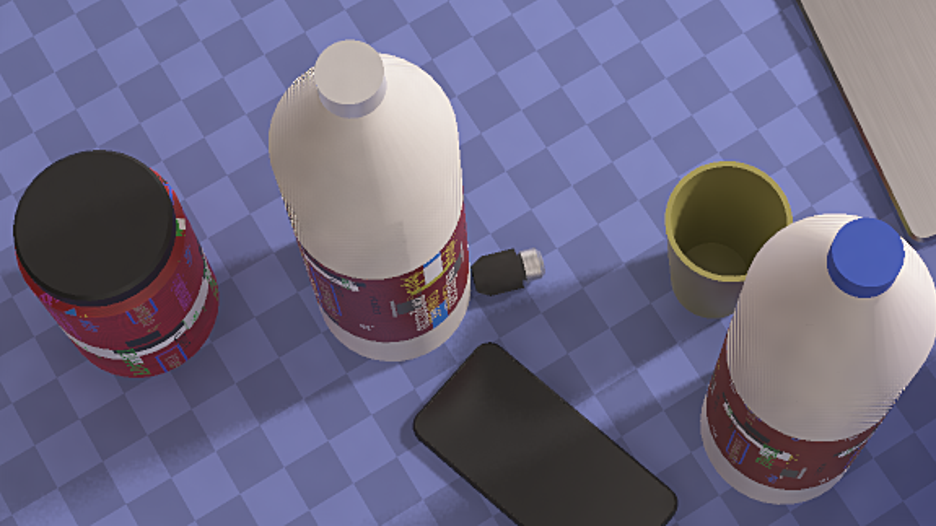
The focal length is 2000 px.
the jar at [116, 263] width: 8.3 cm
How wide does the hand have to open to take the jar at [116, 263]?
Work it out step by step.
Real size ≈ 8.3 cm (as stated)
Answer: 8.3 cm
